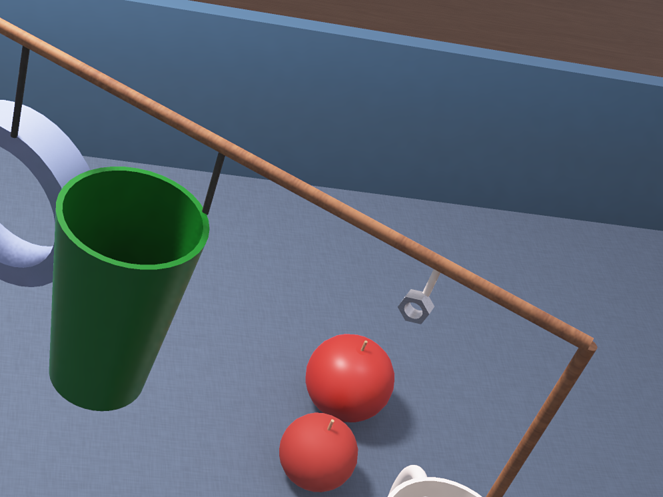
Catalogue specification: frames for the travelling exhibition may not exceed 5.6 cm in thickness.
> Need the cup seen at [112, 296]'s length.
Roughly 12.2 cm.
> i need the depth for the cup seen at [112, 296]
The cup seen at [112, 296] sits about 53 cm away.
